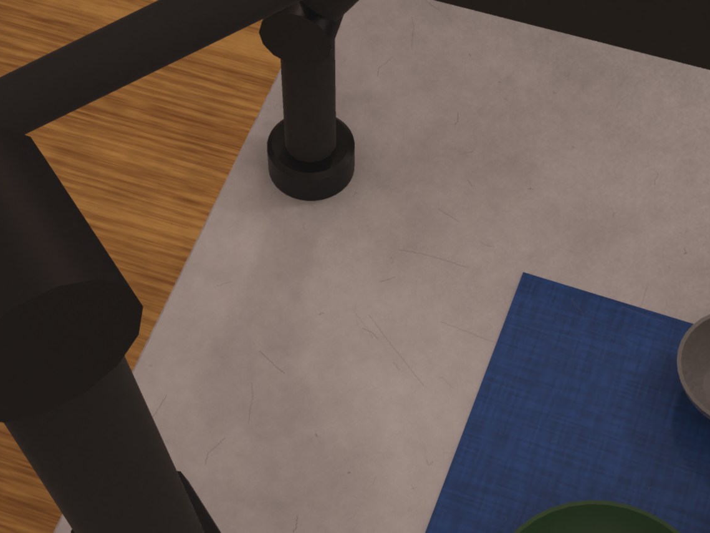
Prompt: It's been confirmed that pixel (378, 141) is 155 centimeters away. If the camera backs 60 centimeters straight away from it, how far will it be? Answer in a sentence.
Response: That would be 215 centimeters.

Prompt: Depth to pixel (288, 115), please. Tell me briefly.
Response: 143.8 centimeters from the camera.

